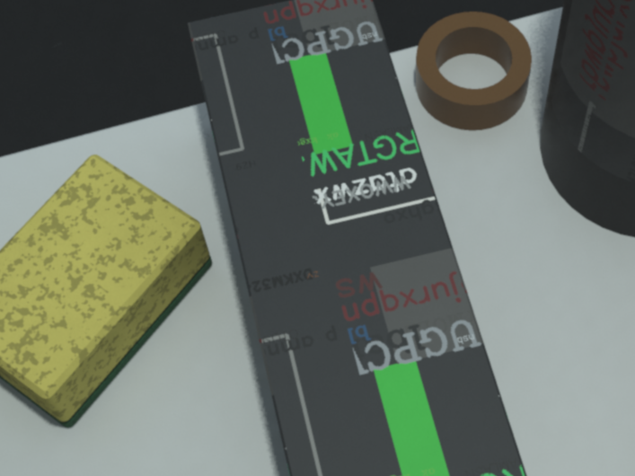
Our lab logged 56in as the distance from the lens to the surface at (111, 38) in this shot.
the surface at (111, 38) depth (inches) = 56
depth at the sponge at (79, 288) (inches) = 18
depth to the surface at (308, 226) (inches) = 17
